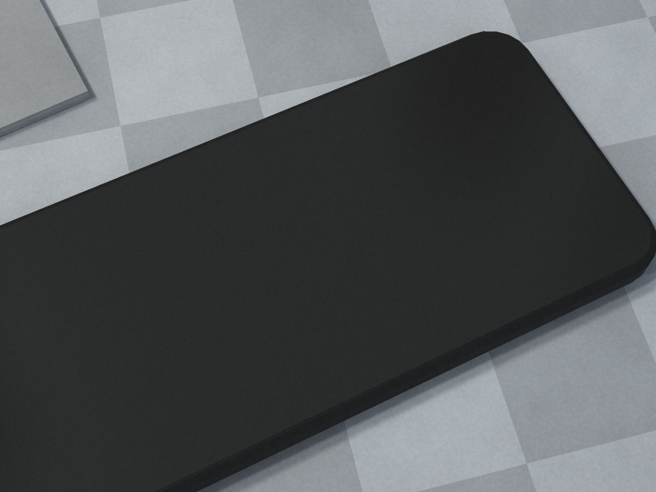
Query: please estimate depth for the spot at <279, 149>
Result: 244 mm.
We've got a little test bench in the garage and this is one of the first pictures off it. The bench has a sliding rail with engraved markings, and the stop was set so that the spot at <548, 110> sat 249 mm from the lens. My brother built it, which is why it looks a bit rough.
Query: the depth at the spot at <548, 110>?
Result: 249 mm.
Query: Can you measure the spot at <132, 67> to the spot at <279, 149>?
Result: 51 mm.
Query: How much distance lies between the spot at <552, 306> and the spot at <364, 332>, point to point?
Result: 43 mm.
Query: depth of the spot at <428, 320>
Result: 224 mm.
